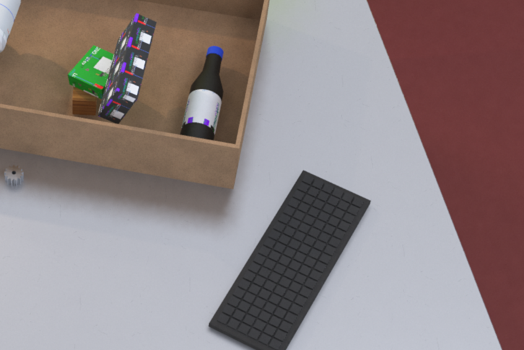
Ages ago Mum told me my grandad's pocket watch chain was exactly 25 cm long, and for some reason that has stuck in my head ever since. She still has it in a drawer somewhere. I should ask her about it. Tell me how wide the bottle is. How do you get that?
Distance from the camera ~ 274.8 cm
Opposite edges: (190, 88), (222, 95)
Span in the image = sqrt((222 - 190)**2 + (95 - 88)**2) = 33 px
Focal length ~ 1540 px
Actual span = distance from the camera * span in the image / focal length = 274.8 * 33 / 1540 = 5.9 cm
